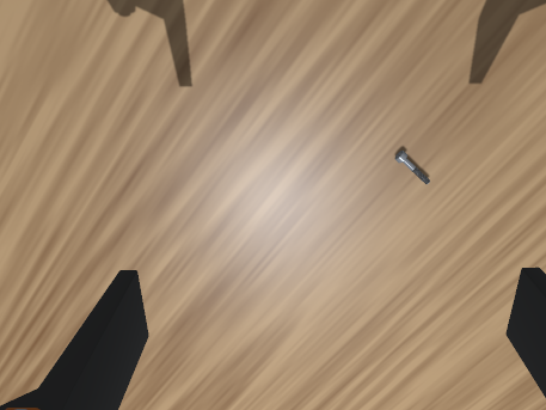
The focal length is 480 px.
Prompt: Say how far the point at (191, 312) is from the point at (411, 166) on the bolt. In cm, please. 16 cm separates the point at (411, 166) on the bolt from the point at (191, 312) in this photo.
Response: 16

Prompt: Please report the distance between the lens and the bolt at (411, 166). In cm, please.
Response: 25.5

